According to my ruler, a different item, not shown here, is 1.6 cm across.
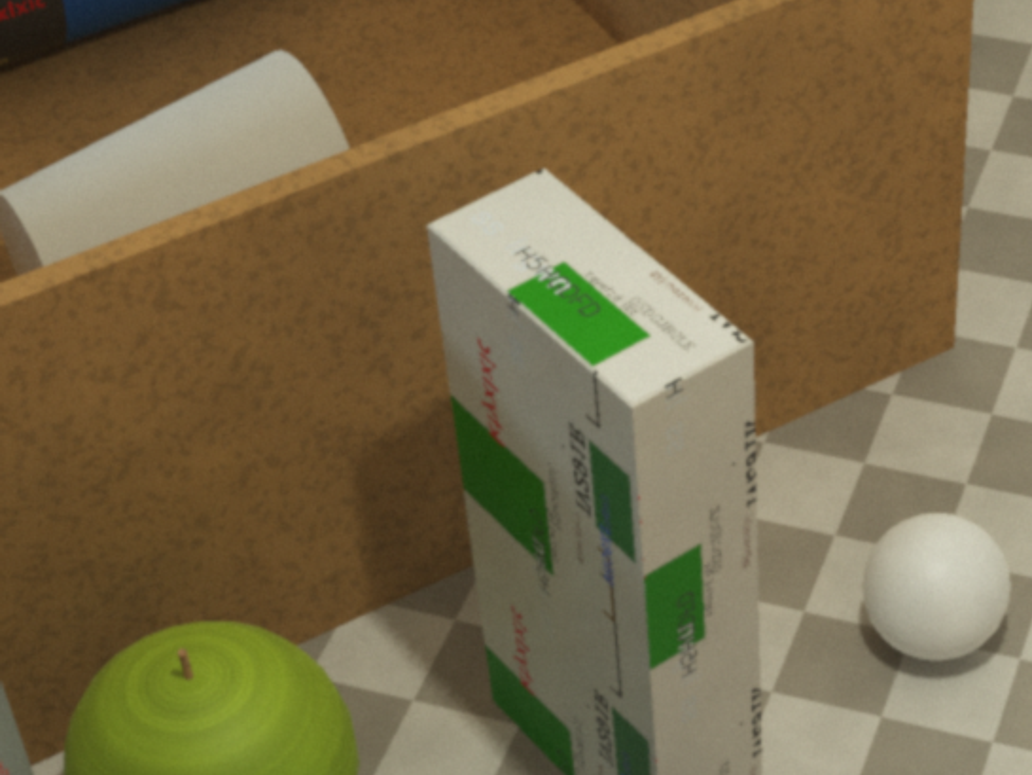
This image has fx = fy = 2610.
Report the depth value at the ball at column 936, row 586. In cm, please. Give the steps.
True size ≈ 4.4 cm
Edges: (864, 586), (1008, 586)
Size in the image = 1008 − 864 = 144 px
Distance from the camera = focal length × true size / size in the image = 2610 × 4.4 / 144 = 79.8 cm
